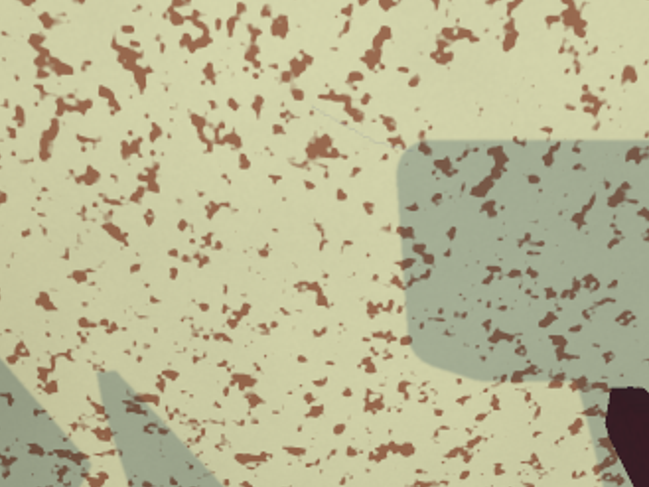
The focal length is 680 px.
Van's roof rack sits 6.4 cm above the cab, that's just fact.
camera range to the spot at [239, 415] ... 11.5 cm.
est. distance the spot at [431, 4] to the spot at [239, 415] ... 7.1 cm.
